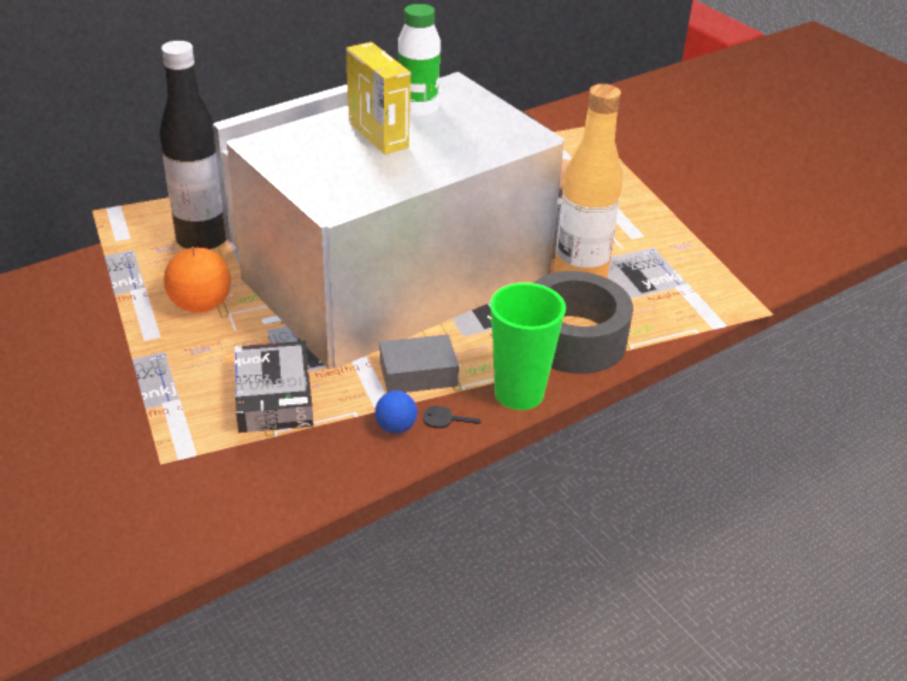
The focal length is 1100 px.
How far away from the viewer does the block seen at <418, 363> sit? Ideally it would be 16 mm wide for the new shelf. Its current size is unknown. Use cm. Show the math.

Real span: about 7.3 cm
Endpoints: (382, 368), (456, 359)
Span in the image = sqrt((456 - 382)^2 + (368 - 359)^2) = 75 px
Depth = focal length * real span / span in the image = 1100 * 7.3 / 75 = 107.1 cm
